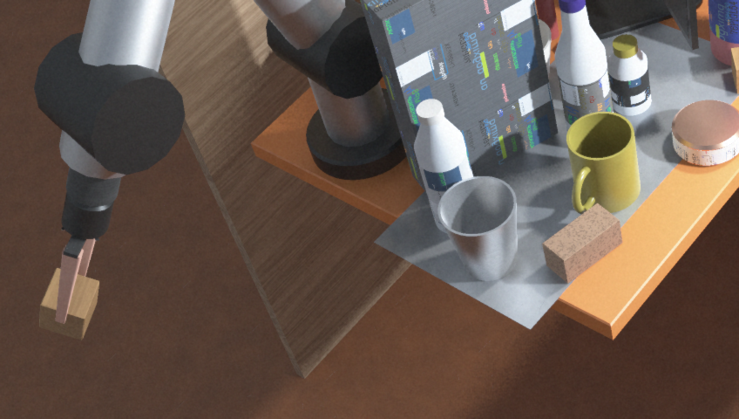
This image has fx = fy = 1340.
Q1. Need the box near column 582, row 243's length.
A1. Approx. 0.1m.

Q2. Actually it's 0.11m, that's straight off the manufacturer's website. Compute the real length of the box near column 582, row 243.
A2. 0.11m.

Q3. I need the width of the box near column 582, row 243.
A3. Approx. 0.06m.

